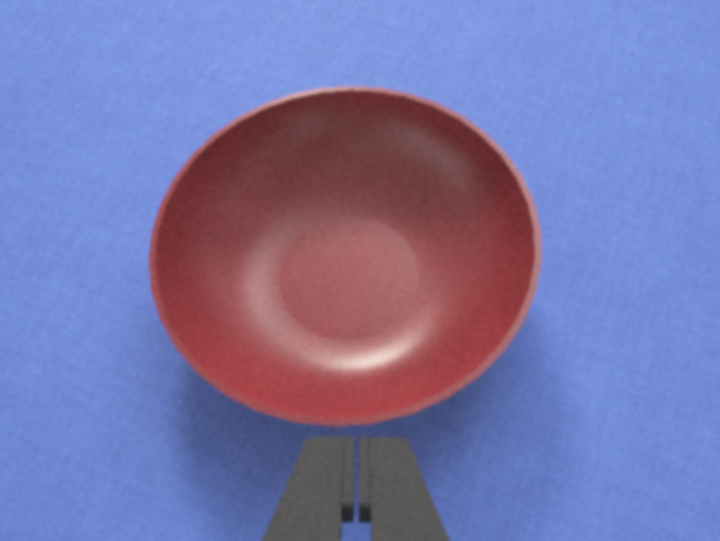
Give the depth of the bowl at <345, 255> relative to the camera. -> The depth at the bowl at <345, 255> is 338 millimeters.
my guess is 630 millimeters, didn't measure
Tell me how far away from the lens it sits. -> Relative to the camera, the bowl at <345, 255> sits at a depth of 338 millimeters.
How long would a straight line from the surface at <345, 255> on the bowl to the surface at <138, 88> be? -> Measured in 3D, the distance from the surface at <345, 255> on the bowl to the surface at <138, 88> is 188 millimeters.
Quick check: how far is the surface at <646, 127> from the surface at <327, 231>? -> The distance from the surface at <646, 127> to the surface at <327, 231> is 200 millimeters.
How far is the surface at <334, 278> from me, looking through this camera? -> The camera sees the surface at <334, 278> at a depth of 332 millimeters.
